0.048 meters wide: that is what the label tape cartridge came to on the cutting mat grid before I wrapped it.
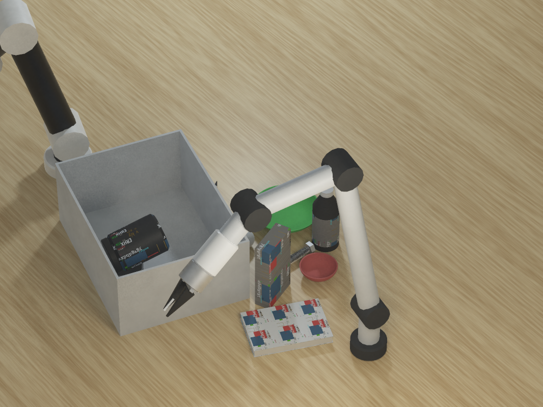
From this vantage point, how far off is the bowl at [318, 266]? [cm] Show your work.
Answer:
Real span ≈ 8.3 cm
Opposite edges: (299, 266), (337, 266)
Span in the image = 337 − 299 = 38 px
Focal length ≈ 2210 px
Distance from the camera = focal length × real span / span in the image = 2210 × 8.3 / 38 = 482.7 cm
